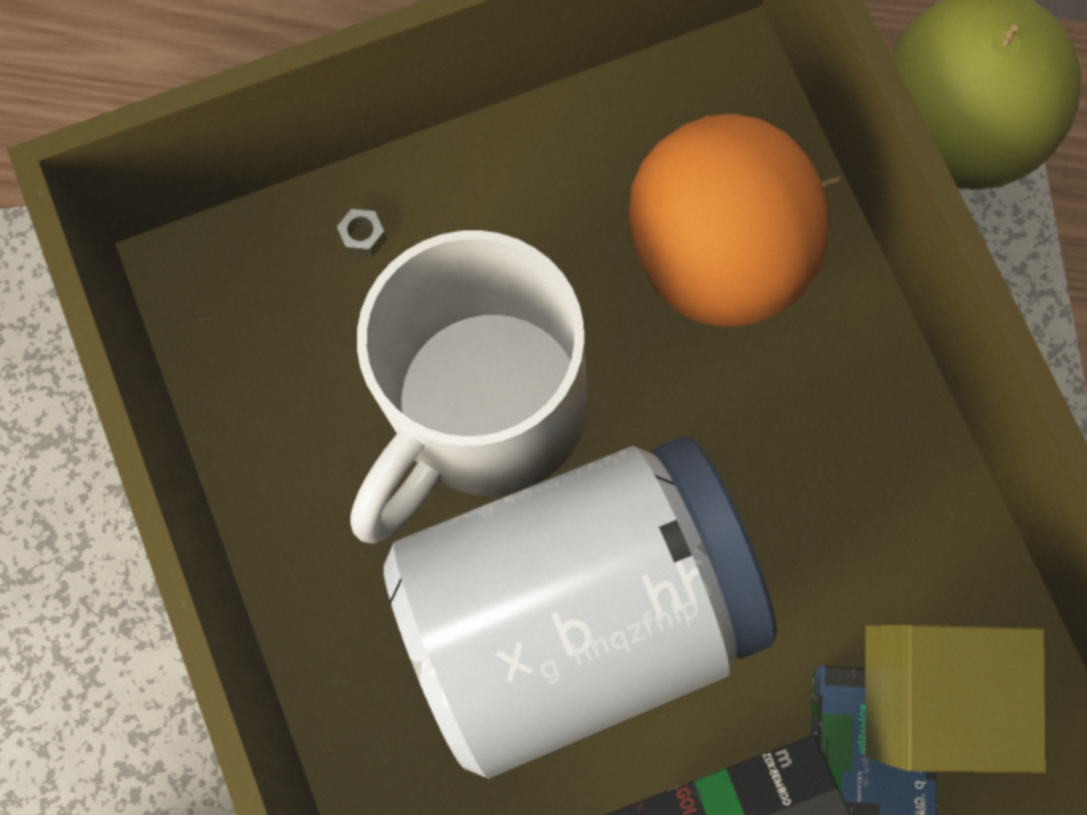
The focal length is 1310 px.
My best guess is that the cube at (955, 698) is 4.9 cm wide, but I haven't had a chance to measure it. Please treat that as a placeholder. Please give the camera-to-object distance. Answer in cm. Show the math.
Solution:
Actual size ≈ 6.0 cm
Edges: (866, 698), (1044, 698)
Apparent size = 1044 − 866 = 178 px
Distance from the camera = focal length × actual size ÷ apparent size = 1310 × 6.0 ÷ 178 = 44.2 cm
